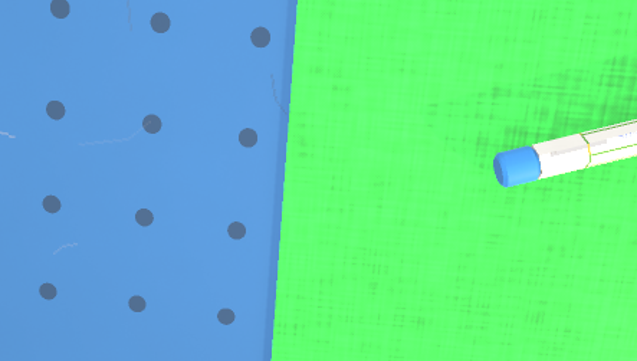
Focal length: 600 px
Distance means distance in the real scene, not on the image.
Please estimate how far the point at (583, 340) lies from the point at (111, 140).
15.1 cm
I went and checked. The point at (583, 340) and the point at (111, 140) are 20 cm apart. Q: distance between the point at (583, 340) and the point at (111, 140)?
20 cm
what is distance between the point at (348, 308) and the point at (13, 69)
15.5 cm
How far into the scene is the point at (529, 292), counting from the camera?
23.7 cm
